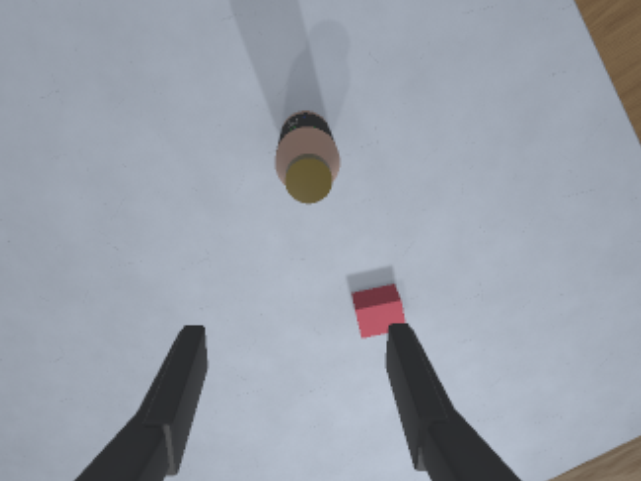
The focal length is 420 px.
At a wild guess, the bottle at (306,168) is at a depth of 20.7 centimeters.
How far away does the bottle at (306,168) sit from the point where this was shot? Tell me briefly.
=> The bottle at (306,168) sits about 26.1 centimeters away.
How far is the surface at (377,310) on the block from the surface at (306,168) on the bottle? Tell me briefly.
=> Somewhere around 23 centimeters.
